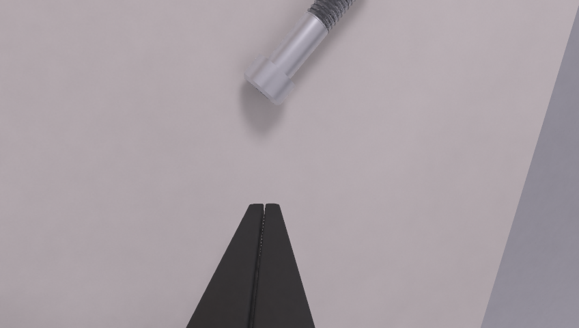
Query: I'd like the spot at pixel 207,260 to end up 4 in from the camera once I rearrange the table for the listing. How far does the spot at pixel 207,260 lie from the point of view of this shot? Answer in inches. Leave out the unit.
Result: 6.3
